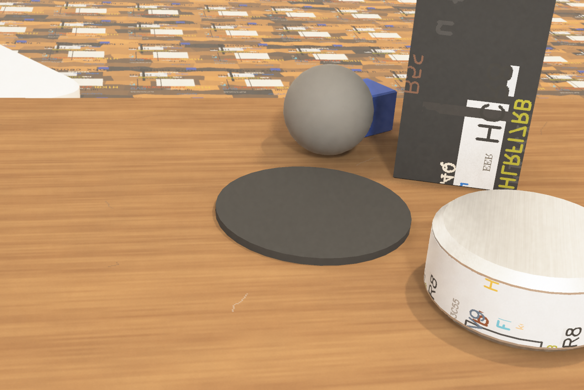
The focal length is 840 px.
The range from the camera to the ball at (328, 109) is 46.9 cm.
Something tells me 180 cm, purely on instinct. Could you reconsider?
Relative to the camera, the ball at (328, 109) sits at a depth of 46.9 cm.
